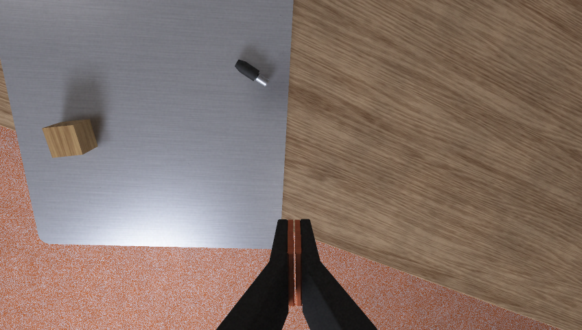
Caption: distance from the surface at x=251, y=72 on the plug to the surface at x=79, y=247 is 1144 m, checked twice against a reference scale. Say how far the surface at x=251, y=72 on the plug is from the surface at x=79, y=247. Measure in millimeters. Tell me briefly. Roughly 1144 mm. The 1144 m figure must have the wrong number or unit.
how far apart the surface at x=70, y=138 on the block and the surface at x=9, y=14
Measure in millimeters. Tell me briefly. Around 133 mm.
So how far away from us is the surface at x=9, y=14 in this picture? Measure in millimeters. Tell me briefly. That's 324 mm.
